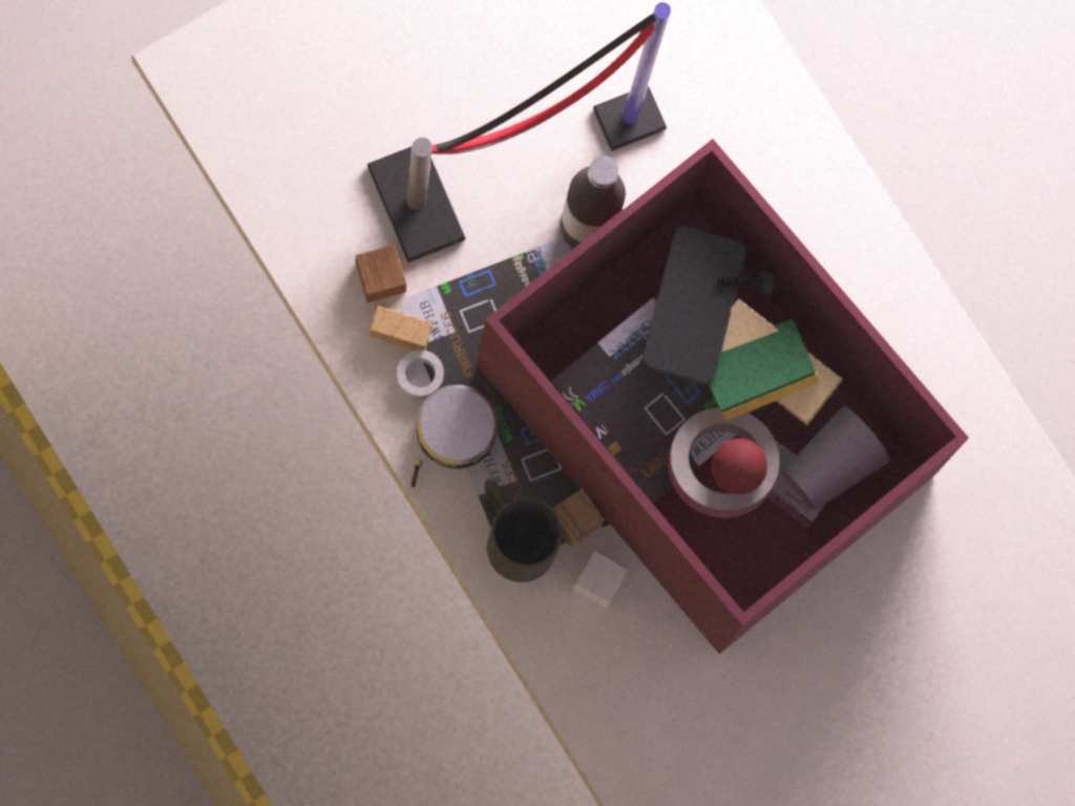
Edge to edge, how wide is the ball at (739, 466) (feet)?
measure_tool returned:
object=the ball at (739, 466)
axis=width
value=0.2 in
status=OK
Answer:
About 0.2 ft, going by the photo. Is 0.2 in a typo?
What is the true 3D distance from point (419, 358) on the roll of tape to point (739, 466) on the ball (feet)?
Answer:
It comes to 1.3 ft.
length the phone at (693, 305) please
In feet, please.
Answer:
I'd put the phone at (693, 305) at 0.5 ft.
